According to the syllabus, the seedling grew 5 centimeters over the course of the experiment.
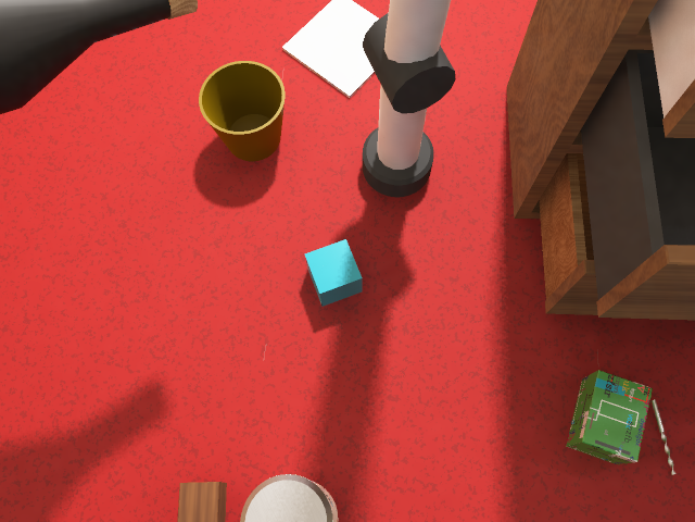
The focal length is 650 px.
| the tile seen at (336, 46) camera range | 74 centimeters |
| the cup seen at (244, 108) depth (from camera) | 70 centimeters |
